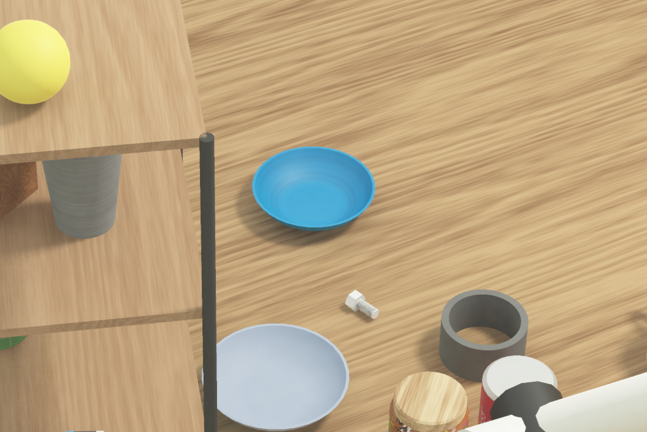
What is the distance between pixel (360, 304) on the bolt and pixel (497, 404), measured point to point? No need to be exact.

The direct distance between pixel (360, 304) on the bolt and pixel (497, 404) works out to 0.5 m.

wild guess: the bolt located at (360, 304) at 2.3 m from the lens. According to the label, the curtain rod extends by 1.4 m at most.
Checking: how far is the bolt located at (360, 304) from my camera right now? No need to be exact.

Relative to the camera, the bolt located at (360, 304) sits at a depth of 2.5 m.

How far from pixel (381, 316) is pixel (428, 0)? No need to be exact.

Measured in 3D, the distance from pixel (428, 0) to pixel (381, 316) is 0.6 m.

